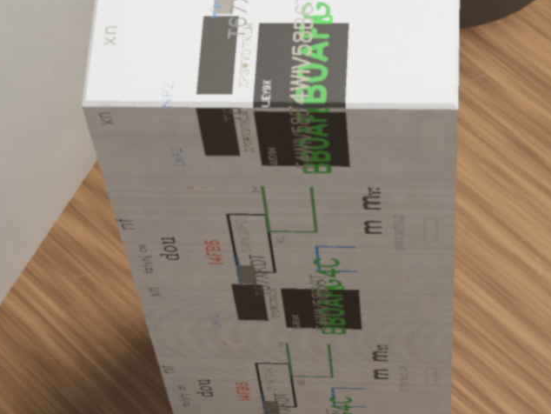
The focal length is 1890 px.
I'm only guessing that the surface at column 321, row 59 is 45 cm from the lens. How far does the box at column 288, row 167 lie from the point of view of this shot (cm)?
roughly 36.5 cm
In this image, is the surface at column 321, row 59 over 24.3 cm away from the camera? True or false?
true
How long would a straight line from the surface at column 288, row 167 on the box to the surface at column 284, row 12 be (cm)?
roughly 3 cm
